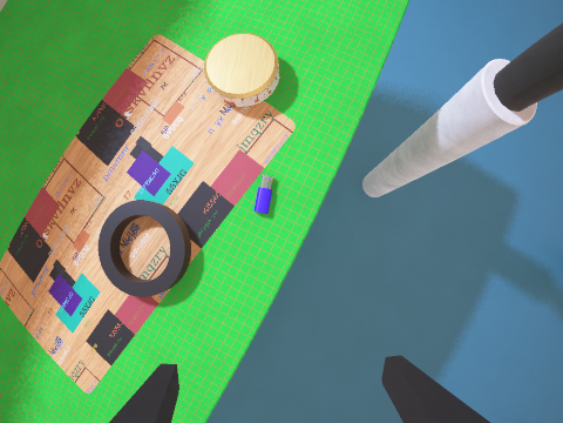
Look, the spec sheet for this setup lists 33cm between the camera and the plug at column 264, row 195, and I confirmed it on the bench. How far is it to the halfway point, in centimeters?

16.5 centimetres.

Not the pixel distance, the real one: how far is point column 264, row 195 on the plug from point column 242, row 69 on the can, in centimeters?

12.2 centimetres.

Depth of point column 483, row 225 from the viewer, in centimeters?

104 centimetres.

